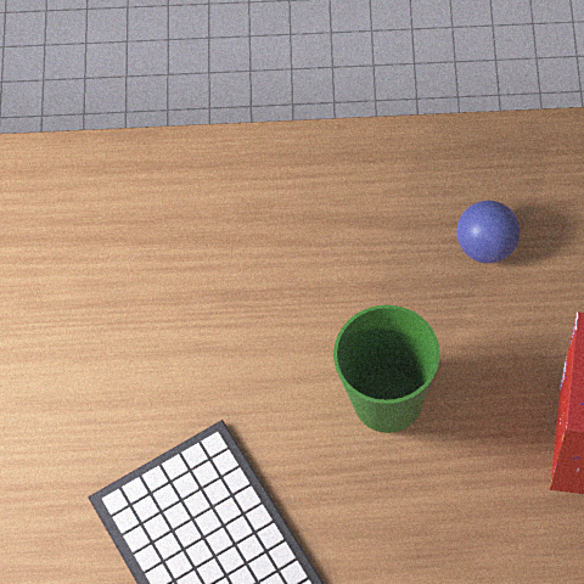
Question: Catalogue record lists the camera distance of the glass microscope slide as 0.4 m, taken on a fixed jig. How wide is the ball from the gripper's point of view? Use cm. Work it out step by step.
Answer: Depth ≈ 145.1 cm
Endpoints: (466, 253), (510, 209)
Span in the image = √((510 − 466)² + (253 − 209)²) = 62 px
Focal length ≈ 1640 px
Real span = depth × span in the image / focal length = 145.1 × 62 / 1640 = 5.5 cm
